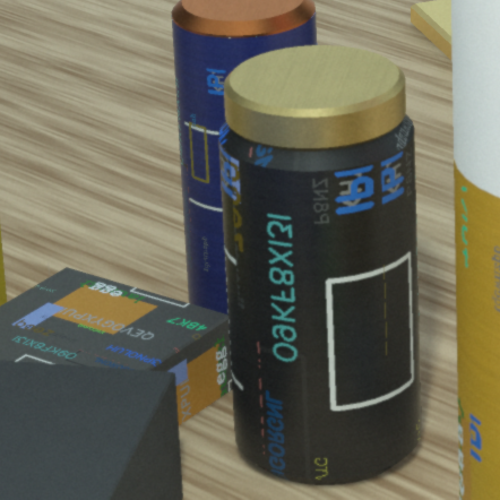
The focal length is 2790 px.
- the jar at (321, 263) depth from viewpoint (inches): 36.3
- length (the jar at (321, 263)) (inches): 5.9
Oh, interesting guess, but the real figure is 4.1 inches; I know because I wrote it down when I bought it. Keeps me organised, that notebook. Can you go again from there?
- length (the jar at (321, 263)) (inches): 4.1
